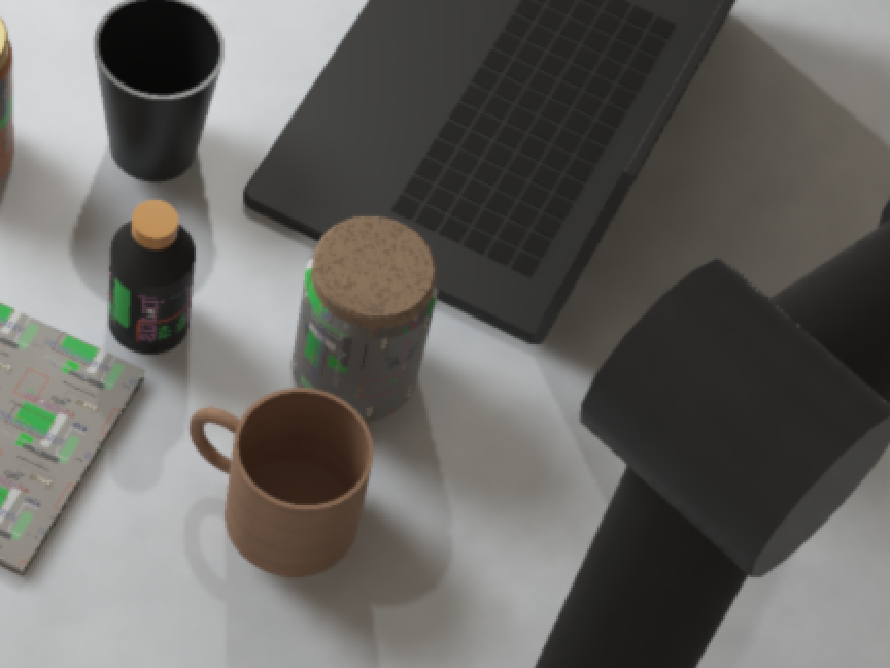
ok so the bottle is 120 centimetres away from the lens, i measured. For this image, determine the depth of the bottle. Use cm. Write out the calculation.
Depth: about 120.0 cm (as stated)
Answer: 120.0 cm
